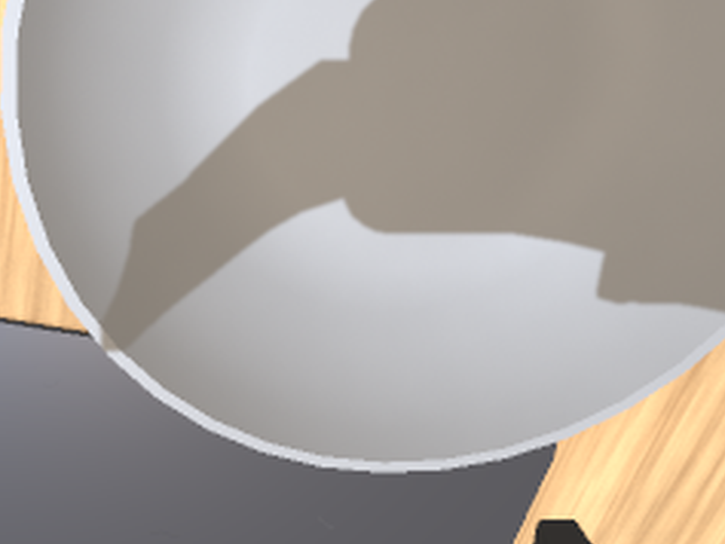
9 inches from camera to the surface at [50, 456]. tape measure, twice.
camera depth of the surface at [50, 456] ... 9 inches
